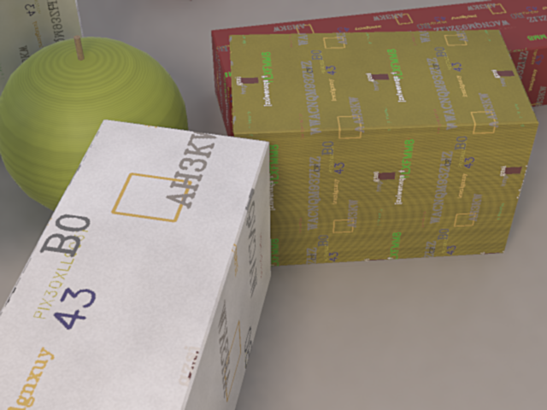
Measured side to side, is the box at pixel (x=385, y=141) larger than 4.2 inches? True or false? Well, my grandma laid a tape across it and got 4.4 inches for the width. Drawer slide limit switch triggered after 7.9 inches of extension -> True.
